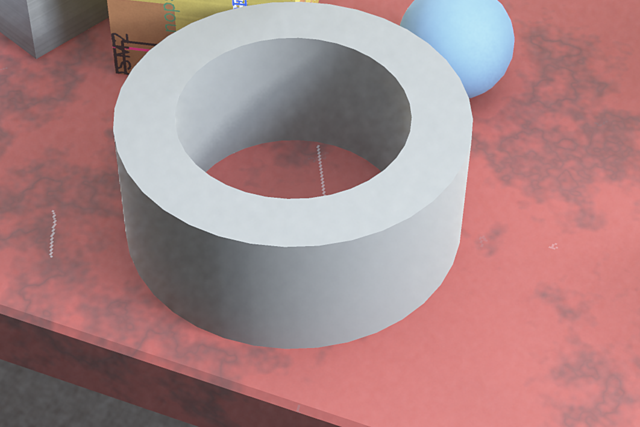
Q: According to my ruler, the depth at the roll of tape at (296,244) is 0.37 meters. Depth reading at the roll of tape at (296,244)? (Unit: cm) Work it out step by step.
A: Distance ~ 37.0 cm (from the question)
No estimate is needed, so the answer is 37.0 cm.
